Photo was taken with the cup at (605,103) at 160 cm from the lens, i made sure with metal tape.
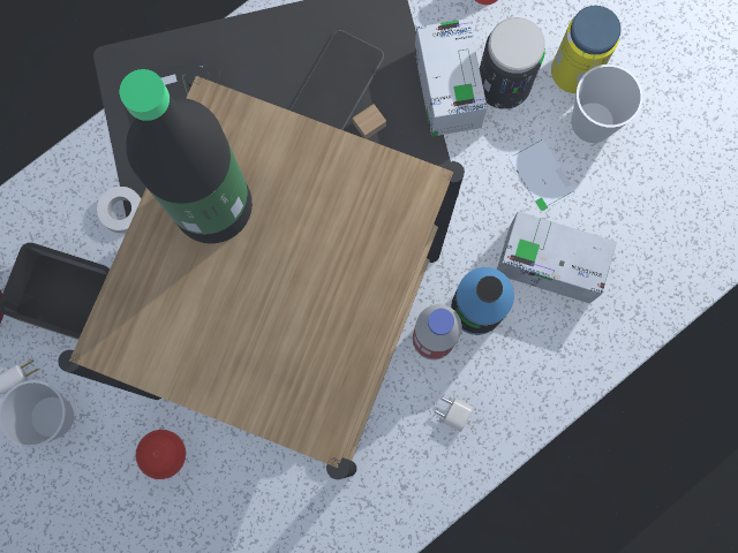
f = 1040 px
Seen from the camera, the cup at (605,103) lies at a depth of 160 cm.
